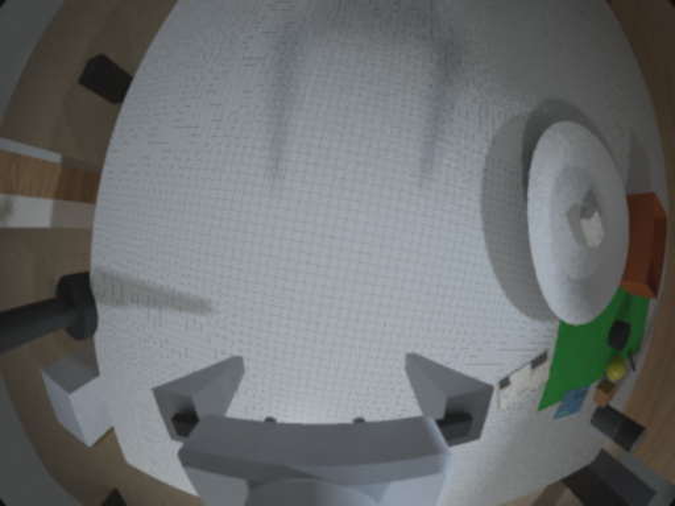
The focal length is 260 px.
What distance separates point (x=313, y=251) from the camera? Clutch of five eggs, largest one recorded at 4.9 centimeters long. Around 22.5 centimeters.
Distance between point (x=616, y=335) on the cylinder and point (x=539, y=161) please Around 32.7 centimeters.
